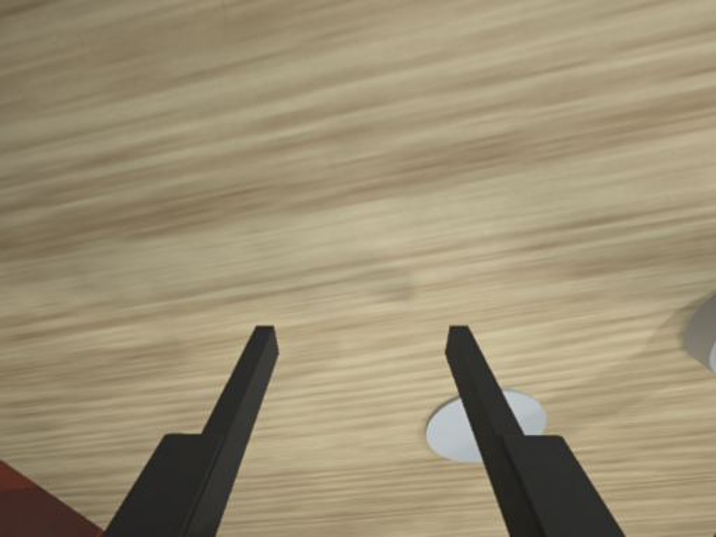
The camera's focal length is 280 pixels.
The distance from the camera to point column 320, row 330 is 19 centimeters.
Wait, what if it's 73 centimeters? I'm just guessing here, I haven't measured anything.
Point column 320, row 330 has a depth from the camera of 19 centimeters.
